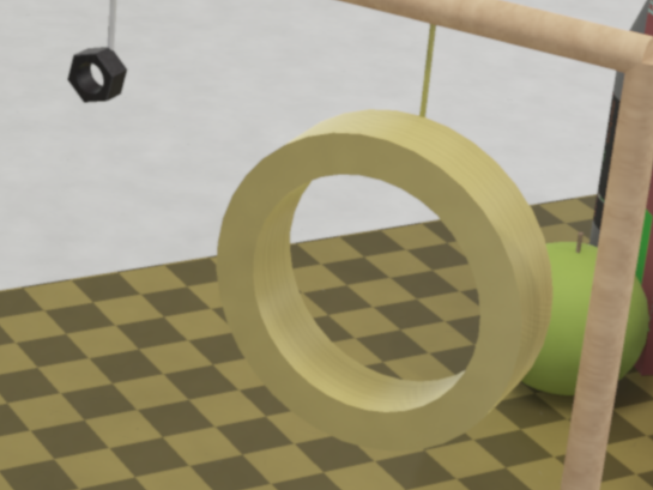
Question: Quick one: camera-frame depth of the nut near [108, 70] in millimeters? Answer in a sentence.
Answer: It's roughly 707 millimetres from the lens.

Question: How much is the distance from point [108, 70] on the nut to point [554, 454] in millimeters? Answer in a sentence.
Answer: I'd say 429 millimetres.

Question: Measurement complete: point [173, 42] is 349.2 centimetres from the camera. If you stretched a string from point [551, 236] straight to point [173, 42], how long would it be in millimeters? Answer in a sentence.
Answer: It comes to 2250 millimetres.

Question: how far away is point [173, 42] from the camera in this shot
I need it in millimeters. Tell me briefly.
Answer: Depth: 3492 millimetres.

